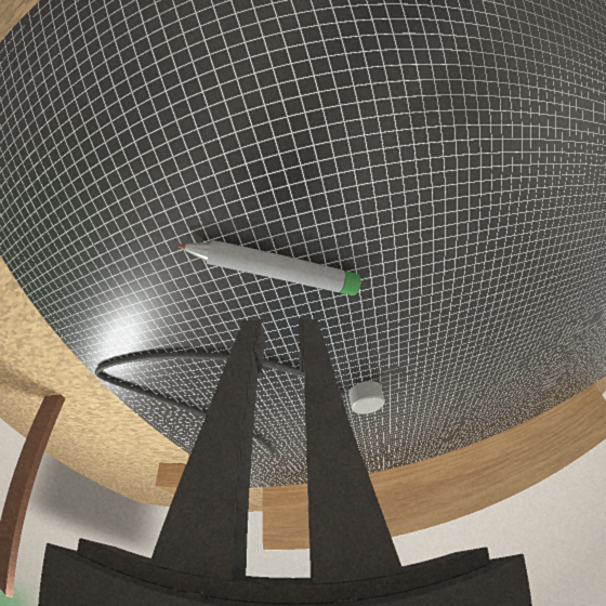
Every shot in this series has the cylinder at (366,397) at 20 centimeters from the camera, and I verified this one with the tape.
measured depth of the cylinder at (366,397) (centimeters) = 20
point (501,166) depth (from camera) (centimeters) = 11
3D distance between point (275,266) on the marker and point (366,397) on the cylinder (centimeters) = 12.7
